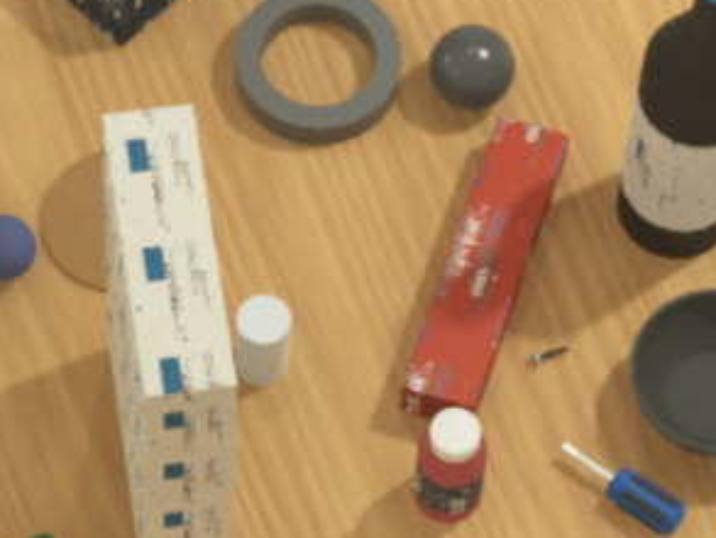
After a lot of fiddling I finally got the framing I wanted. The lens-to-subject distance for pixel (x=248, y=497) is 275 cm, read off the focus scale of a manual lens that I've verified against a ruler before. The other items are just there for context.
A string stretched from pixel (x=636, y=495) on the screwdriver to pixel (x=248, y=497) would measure 24 cm.
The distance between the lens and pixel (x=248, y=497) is 275 cm.
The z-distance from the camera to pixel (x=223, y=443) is 251 cm.
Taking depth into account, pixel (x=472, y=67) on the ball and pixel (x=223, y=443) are 42 cm apart.
